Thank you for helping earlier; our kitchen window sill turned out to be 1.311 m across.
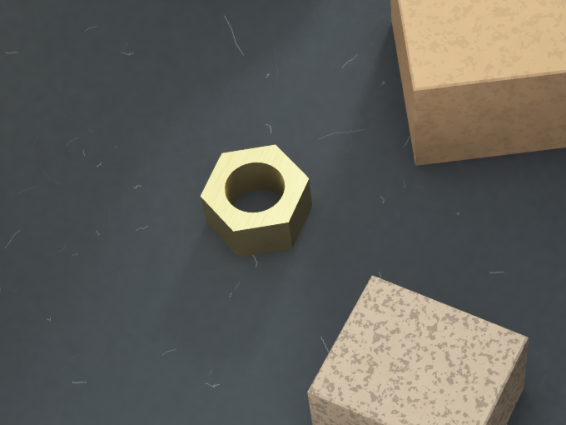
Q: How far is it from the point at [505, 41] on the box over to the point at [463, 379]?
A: 0.147 m
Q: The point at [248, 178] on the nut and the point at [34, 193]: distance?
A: 0.092 m
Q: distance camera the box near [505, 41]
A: 0.647 m
